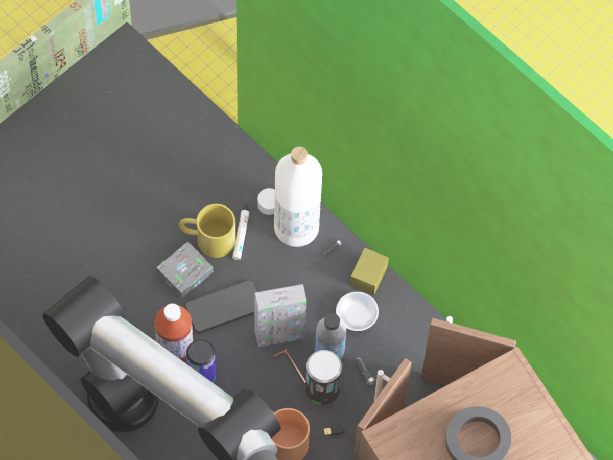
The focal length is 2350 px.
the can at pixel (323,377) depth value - 4.4 m
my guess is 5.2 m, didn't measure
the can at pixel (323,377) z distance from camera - 4.4 m
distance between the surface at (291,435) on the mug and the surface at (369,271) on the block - 0.4 m
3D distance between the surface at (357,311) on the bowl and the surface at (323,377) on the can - 0.2 m
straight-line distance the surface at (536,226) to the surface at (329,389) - 0.6 m
